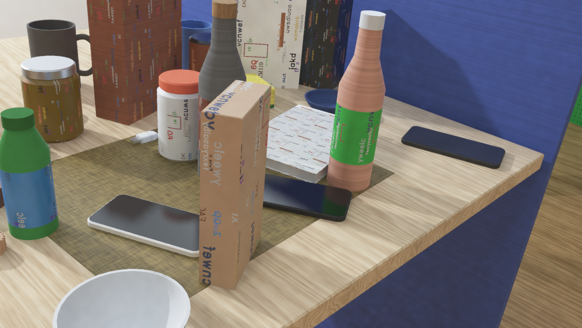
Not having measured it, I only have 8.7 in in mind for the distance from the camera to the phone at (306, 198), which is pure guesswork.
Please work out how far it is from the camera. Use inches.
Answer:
27.4
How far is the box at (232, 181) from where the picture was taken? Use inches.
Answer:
19.1
